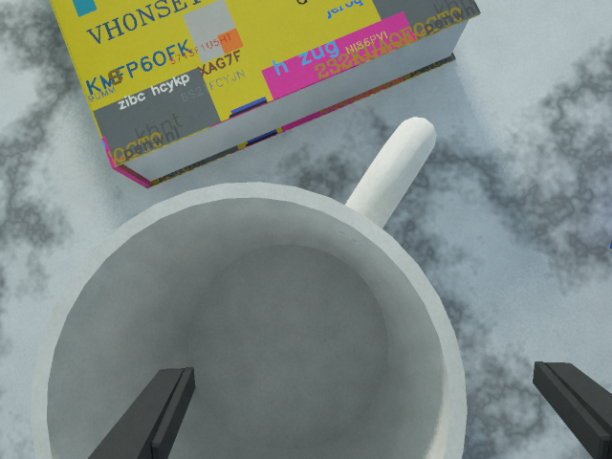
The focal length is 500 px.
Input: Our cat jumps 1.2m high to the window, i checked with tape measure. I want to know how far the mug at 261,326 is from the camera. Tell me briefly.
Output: The mug at 261,326 has a depth from the camera of 0.185m.
